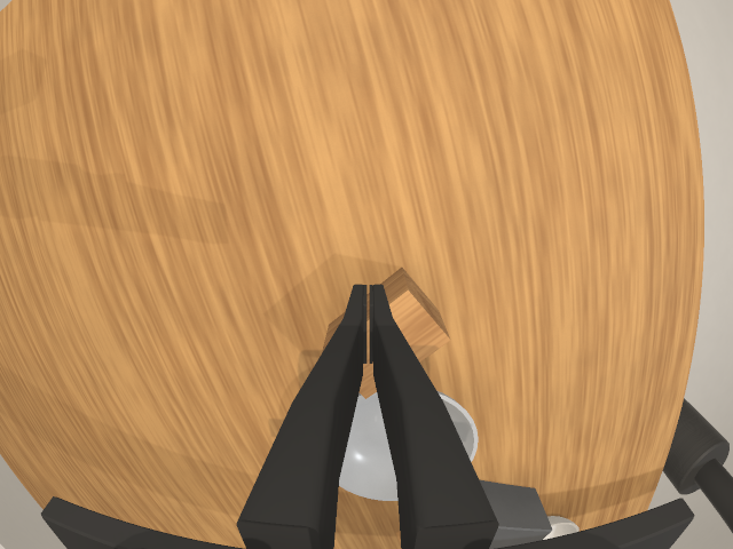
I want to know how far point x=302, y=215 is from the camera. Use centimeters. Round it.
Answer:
about 23 cm
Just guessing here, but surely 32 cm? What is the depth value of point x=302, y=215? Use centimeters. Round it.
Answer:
about 23 cm
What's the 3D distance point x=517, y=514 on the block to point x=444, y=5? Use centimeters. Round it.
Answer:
about 39 cm
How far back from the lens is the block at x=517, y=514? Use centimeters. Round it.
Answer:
about 26 cm
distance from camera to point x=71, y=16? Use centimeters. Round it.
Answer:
about 18 cm
